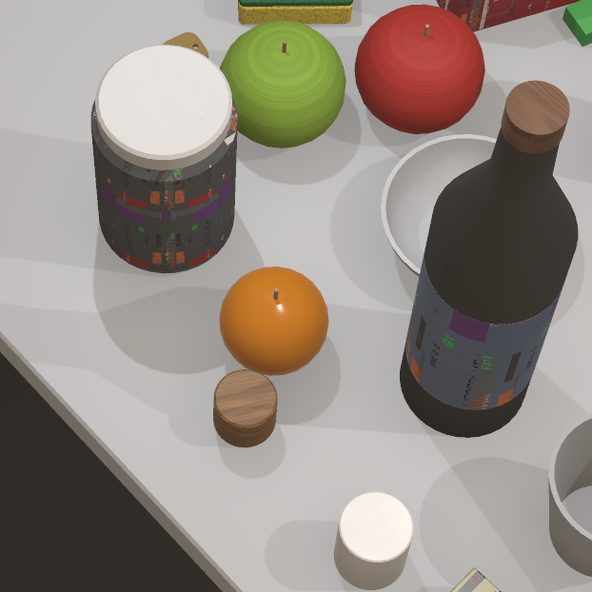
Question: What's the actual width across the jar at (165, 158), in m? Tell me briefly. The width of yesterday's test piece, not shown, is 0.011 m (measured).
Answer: Just about 0.08 m.

